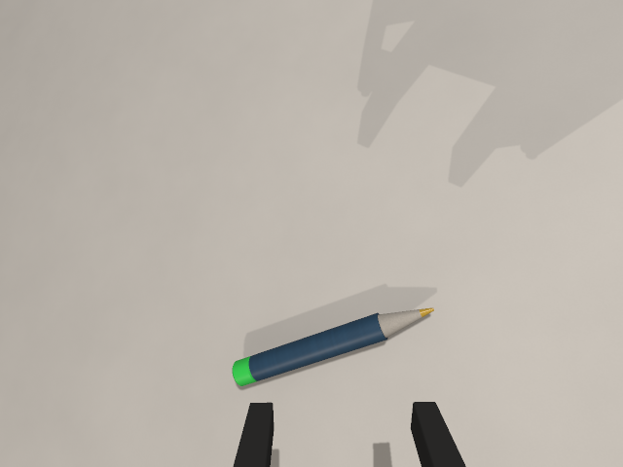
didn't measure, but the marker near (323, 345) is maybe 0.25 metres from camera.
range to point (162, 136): 0.31 metres
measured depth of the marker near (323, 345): 0.21 metres
